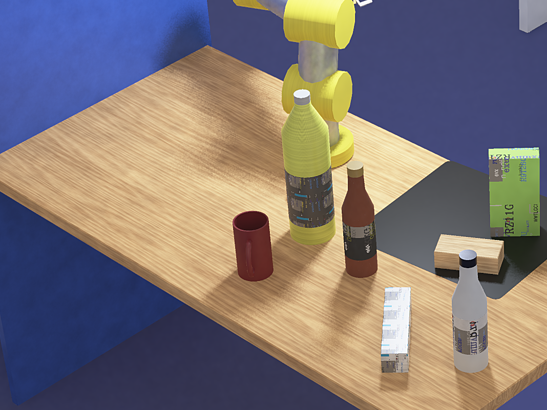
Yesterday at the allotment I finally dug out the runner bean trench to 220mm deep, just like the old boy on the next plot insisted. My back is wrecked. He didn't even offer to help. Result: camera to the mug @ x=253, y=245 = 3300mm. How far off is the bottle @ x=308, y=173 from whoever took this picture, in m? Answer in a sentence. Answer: The z-distance from the camera to the bottle @ x=308, y=173 is 3.33 meters.
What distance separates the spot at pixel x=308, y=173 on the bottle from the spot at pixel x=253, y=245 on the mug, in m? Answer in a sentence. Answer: From the spot at pixel x=308, y=173 on the bottle to the spot at pixel x=253, y=245 on the mug it is 0.15 meters.
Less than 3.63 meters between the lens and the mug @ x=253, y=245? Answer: Yep.
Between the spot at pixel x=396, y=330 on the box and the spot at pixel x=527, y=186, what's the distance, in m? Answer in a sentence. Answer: Measured point to point, the spot at pixel x=396, y=330 on the box and the spot at pixel x=527, y=186 are 0.37 meters apart.
